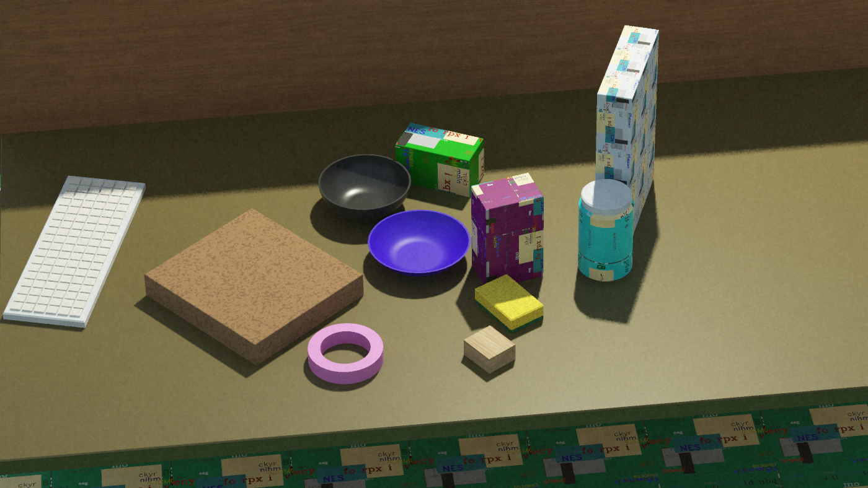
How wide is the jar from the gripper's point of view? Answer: 0.3 feet
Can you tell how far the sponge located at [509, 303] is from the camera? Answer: 14.8 feet
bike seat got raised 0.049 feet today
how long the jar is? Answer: 0.5 feet
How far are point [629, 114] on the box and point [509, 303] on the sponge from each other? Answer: 1.1 feet
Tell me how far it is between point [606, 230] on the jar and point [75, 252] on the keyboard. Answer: 2.7 feet
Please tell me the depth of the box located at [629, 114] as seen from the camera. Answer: 14.7 feet
